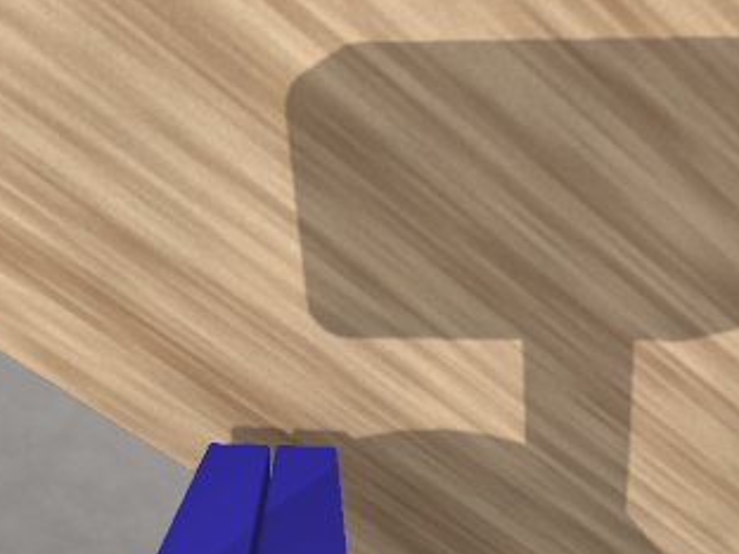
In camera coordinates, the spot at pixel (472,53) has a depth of 3.3 inches.
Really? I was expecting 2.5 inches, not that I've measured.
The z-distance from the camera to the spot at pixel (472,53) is 3.3 inches.
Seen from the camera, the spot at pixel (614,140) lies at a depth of 3.4 inches.
